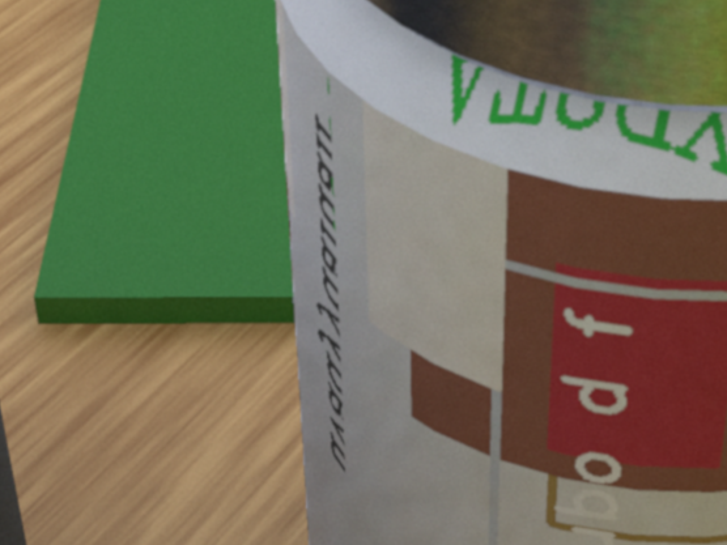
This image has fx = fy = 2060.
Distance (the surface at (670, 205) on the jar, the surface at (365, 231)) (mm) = 32
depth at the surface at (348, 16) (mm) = 180
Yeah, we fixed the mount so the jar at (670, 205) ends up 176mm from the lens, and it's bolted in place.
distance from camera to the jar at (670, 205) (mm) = 176
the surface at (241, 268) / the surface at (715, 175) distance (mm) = 146
